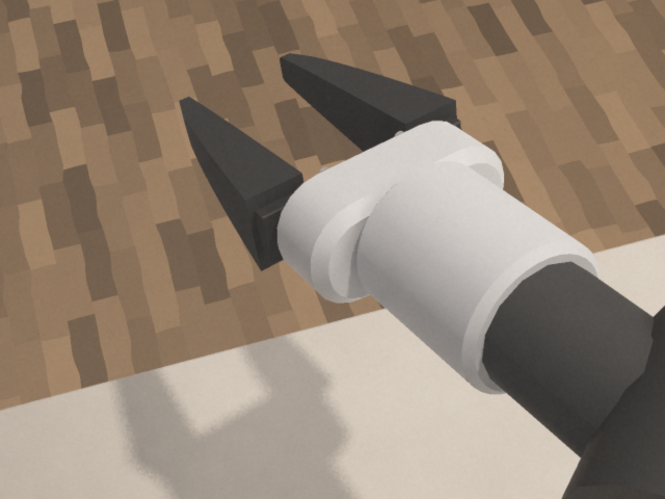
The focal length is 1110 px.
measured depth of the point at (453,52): 68 inches
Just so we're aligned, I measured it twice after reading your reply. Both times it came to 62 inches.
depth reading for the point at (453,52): 62 inches
